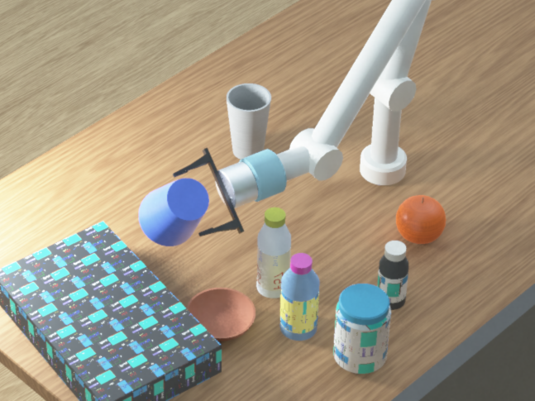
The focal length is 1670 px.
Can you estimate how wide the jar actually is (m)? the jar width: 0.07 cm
Roughly 0.07 metres. The 0.07 cm figure must have the wrong number or unit.

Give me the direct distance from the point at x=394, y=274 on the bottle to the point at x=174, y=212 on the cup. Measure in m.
roughly 0.33 metres

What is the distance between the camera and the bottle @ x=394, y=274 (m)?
Estimated at 2.39 metres.

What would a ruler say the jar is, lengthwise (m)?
Approximately 0.13 metres.

